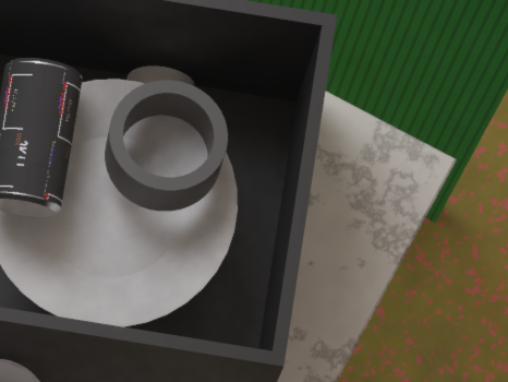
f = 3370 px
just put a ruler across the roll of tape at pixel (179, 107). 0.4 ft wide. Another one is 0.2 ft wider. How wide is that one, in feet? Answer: 0.6 ft
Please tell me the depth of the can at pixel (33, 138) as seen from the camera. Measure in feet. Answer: 11.6 ft
